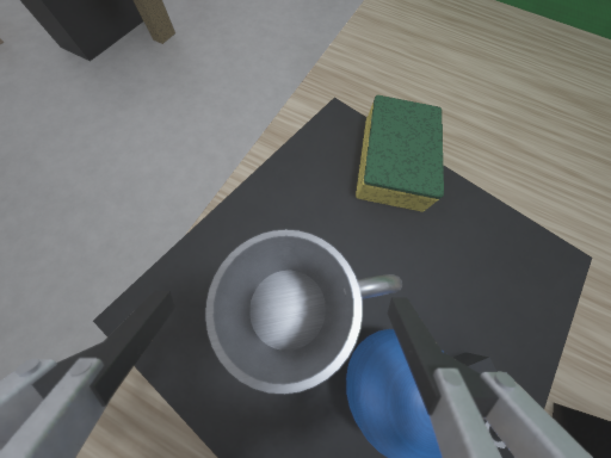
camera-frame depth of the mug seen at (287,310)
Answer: Approx. 181 mm.
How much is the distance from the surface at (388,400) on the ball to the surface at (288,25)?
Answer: Approx. 2146 mm.
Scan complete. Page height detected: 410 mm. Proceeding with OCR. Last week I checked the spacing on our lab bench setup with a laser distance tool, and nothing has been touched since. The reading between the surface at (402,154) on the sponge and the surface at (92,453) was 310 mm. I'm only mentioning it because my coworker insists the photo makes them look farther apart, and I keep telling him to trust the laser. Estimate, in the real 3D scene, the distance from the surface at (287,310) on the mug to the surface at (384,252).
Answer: Approx. 99 mm.
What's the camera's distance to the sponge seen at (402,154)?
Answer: Approx. 204 mm.
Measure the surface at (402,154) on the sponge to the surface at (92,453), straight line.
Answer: 310 mm.
